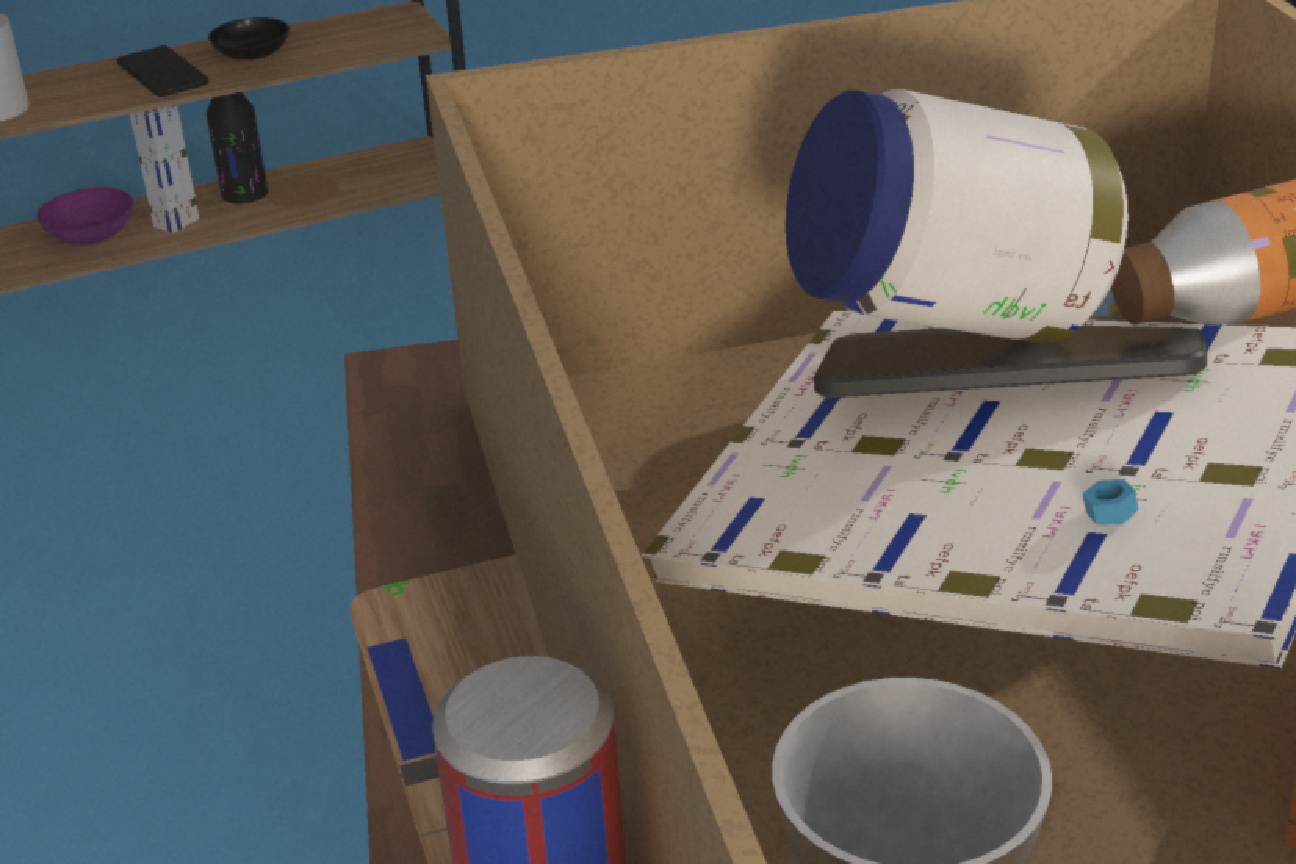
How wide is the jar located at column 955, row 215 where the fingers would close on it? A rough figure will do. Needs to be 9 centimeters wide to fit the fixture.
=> 8 centimeters
